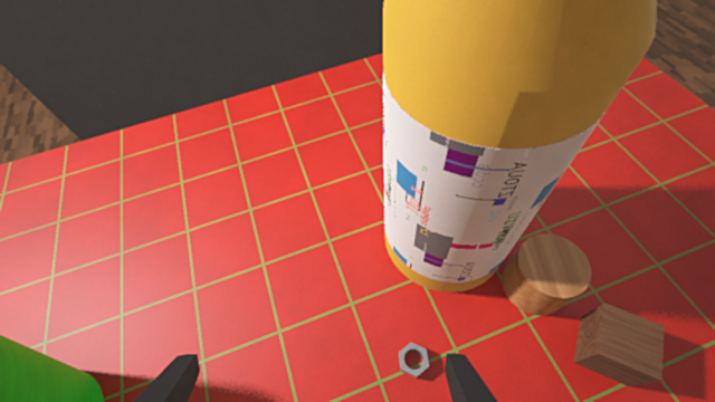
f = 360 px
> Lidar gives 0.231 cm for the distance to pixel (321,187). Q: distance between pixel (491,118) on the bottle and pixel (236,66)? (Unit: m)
About 0.582 m apart.
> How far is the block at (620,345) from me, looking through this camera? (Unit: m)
Approximately 0.149 m.
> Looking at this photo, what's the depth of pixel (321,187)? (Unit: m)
Roughly 0.231 m. The 0.231 cm figure must have the wrong number or unit.
